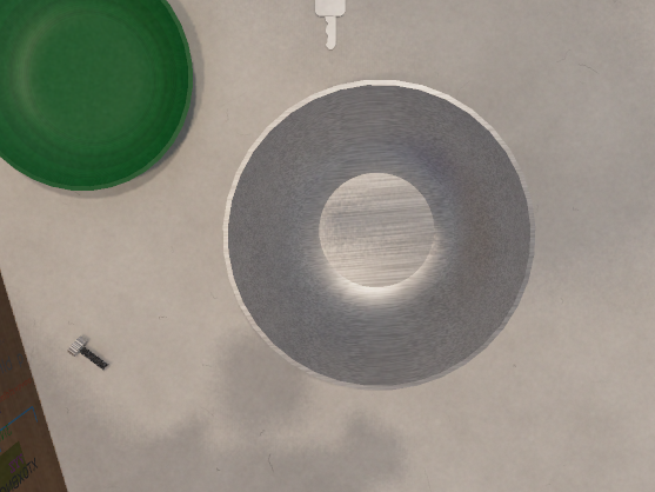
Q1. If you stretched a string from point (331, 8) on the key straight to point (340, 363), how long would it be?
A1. 23.7 cm

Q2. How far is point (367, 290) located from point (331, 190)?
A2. 7.5 cm

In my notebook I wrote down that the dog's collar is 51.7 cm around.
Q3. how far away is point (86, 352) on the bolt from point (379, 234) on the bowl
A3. 22.5 cm

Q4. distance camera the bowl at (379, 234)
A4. 45.8 cm

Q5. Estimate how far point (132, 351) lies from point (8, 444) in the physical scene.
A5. 46.9 cm

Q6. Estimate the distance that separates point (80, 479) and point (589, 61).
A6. 47.6 cm

